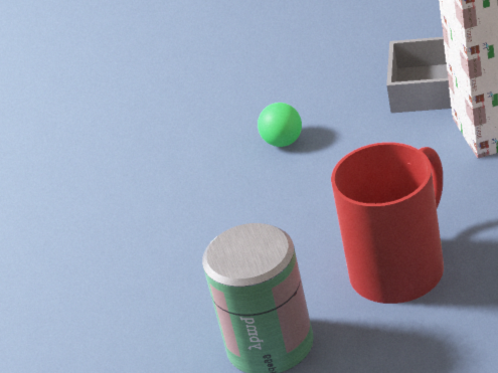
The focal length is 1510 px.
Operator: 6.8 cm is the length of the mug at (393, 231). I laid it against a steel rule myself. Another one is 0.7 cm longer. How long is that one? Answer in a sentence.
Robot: It works out to 7.5 cm.
